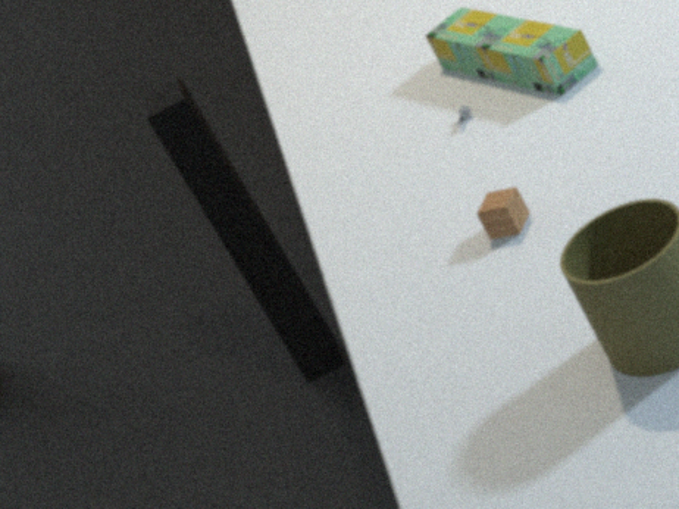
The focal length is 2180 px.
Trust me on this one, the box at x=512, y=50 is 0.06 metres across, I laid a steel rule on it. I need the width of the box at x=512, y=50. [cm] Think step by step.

Physical span = 6.0 cm (given)
So the width is 6.0 cm.
